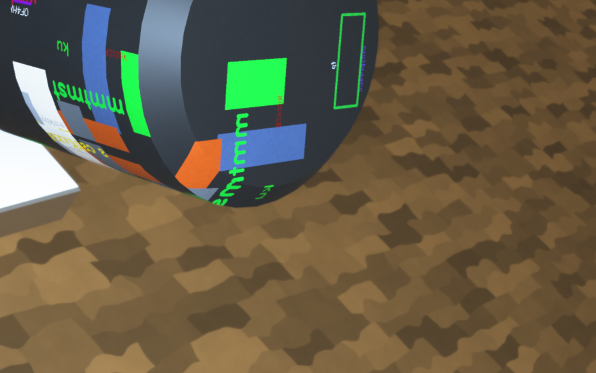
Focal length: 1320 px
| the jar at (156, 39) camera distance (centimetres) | 26.3 |
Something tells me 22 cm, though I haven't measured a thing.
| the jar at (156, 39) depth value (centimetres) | 26.3 |
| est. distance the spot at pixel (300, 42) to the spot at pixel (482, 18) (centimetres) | 320.2 |
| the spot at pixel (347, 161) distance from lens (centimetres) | 244.9 |
